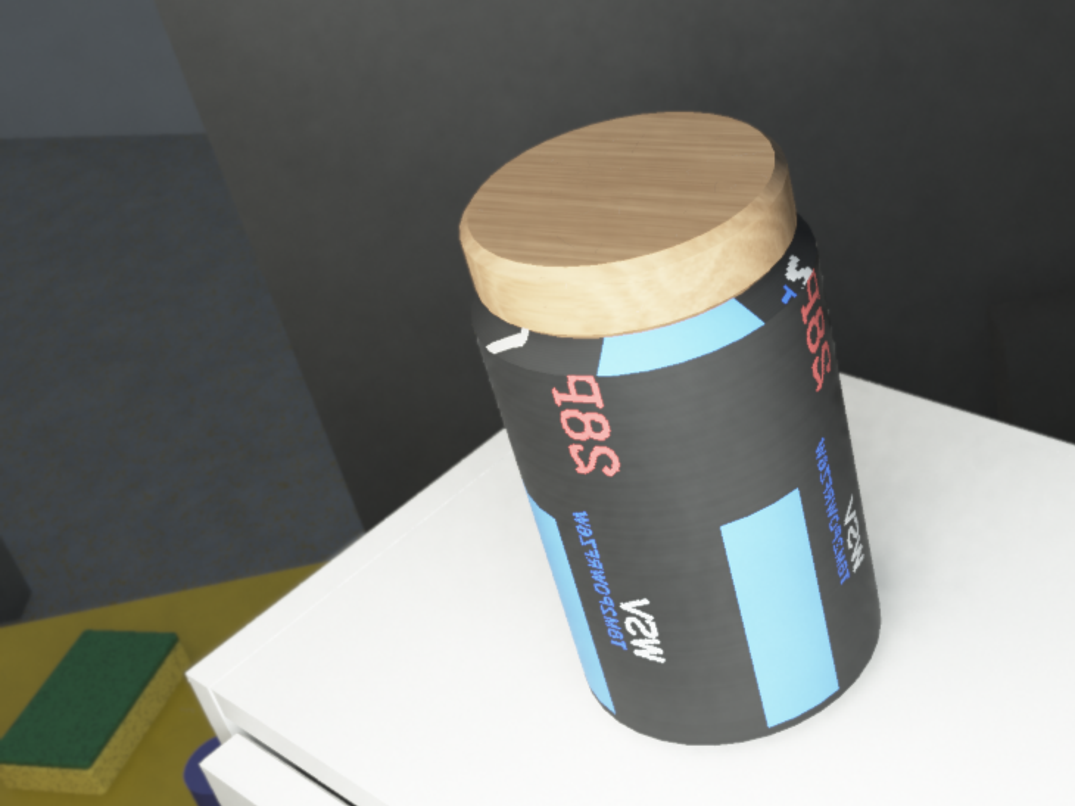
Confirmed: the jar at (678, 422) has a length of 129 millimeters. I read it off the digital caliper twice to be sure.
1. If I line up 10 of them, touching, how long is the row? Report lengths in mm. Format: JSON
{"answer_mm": 1290}
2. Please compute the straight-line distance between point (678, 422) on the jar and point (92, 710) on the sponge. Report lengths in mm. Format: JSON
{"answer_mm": 738}
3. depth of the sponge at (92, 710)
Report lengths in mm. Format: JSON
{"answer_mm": 918}
